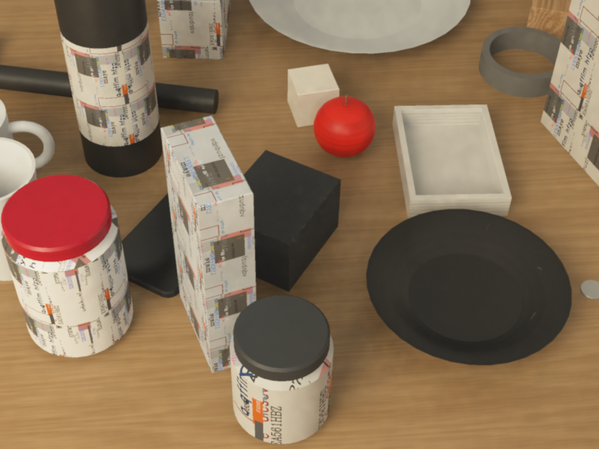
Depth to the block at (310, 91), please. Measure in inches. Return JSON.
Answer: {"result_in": 38.2}
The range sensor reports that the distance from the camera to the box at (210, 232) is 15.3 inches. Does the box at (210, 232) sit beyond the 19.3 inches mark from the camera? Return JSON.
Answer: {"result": false}
